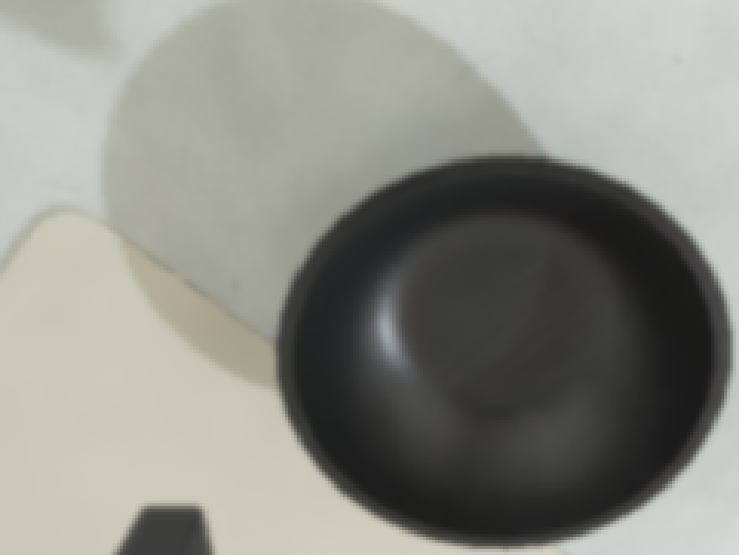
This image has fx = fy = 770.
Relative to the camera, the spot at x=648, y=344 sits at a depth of 15cm.
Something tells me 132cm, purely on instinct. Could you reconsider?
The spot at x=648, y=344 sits 15cm from the camera.
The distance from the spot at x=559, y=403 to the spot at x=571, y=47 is 7cm.
